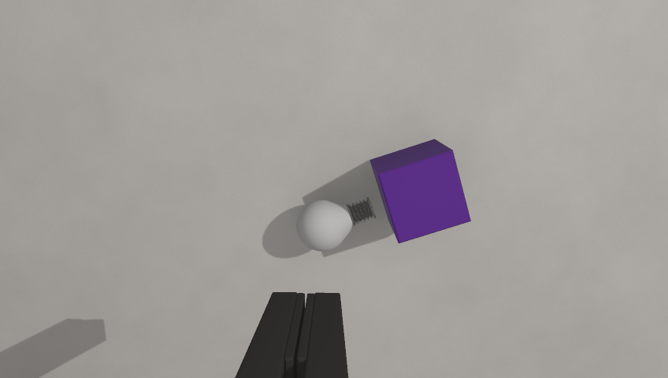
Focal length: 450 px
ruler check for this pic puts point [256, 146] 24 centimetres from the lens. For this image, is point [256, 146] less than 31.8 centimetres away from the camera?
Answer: yes
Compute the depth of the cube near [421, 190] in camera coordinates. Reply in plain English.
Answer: The cube near [421, 190] sits 21.1 centimetres from the camera.
